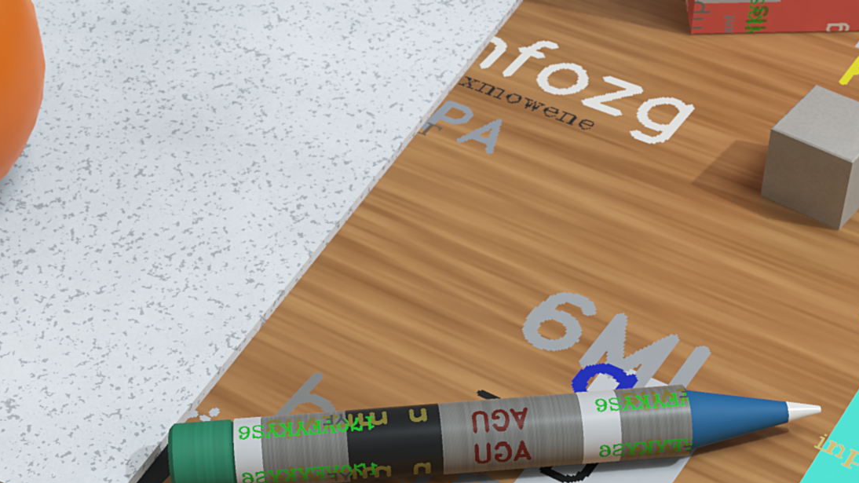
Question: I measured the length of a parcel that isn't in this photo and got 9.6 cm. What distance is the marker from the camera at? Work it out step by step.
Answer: Actual span: about 13.8 cm
Edge pixels: (169, 459), (820, 409)
Span in pixels = sqrt((820 - 169)^2 + (459 - 409)^2) = 653 px
Focal length: about 1670 px
Distance from the camera = focal length * actual span / span in pixels = 1670 * 13.8 / 653 = 35.3 cm
